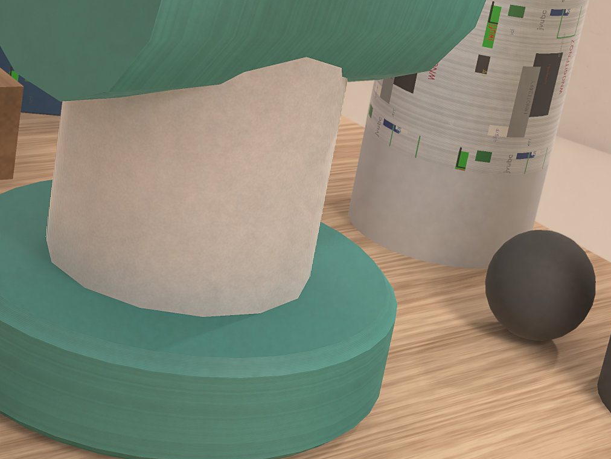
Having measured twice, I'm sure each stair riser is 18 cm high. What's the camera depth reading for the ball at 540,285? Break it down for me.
Physical span ≈ 3.9 cm
Edge pixels: (485, 285), (595, 285)
Span in the image = 595 − 485 = 110 px
Focal length ≈ 1600 px
Depth = focal length × physical span ÷ span in the image = 1600 × 3.9 ÷ 110 = 56.7 cm
